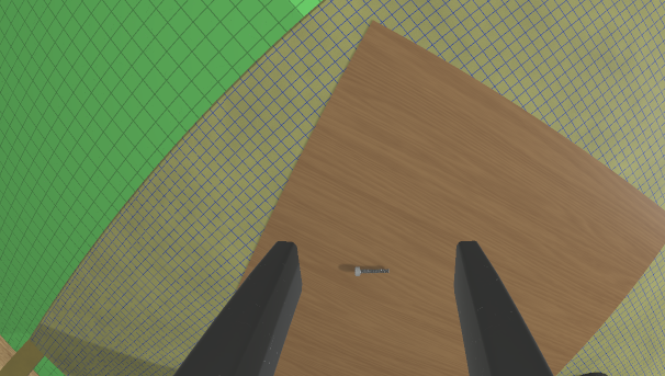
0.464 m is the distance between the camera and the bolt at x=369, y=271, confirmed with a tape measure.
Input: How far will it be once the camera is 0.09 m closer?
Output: Going by the figure you gave, it's 0.374 m.
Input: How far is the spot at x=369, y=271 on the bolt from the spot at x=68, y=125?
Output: I get 1.761 m.
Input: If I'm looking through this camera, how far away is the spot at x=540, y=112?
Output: The depth is 0.386 m.
